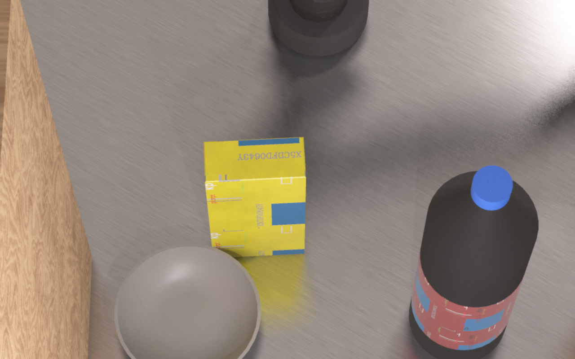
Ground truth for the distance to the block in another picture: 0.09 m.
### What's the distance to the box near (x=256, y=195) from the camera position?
about 1.55 m

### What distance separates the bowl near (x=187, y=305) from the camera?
about 1.67 m

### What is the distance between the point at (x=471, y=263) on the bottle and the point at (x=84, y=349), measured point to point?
about 0.39 m

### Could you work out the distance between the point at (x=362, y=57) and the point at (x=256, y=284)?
about 0.25 m

